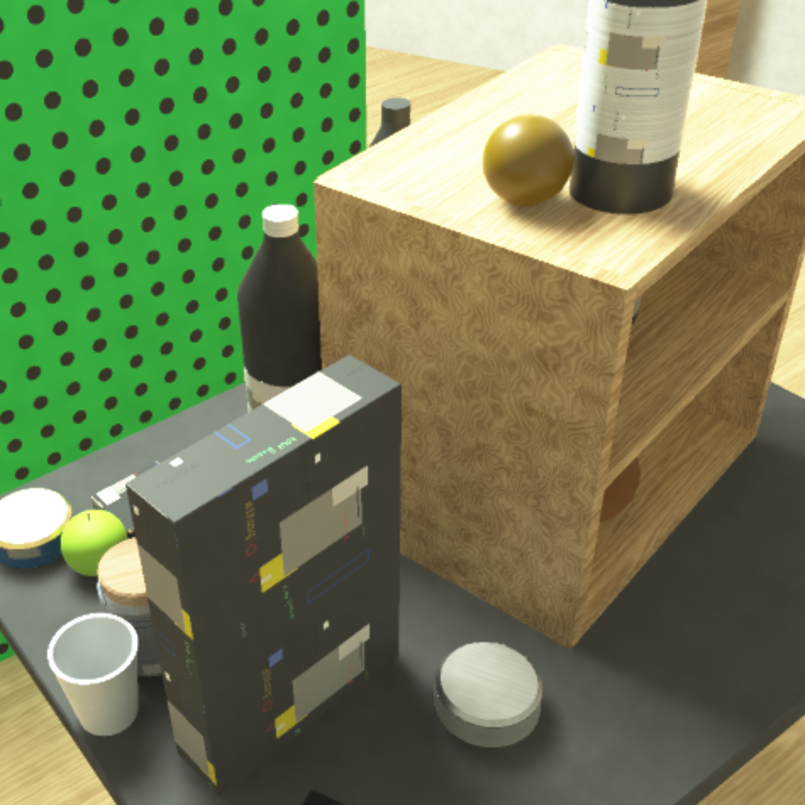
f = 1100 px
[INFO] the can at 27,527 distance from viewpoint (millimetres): 1060
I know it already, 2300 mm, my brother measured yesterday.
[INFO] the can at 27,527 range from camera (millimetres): 2300
